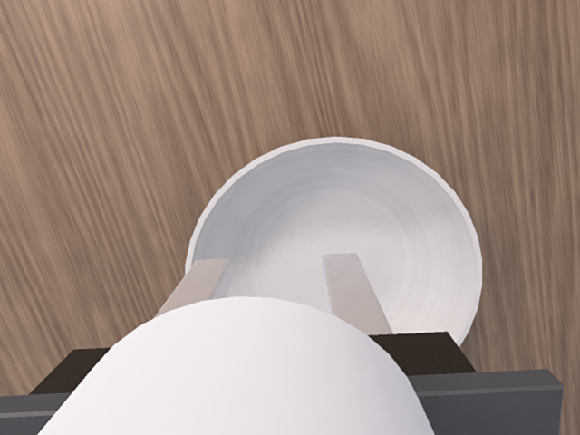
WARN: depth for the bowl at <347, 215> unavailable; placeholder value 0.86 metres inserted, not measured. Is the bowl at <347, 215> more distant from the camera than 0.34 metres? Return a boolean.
False
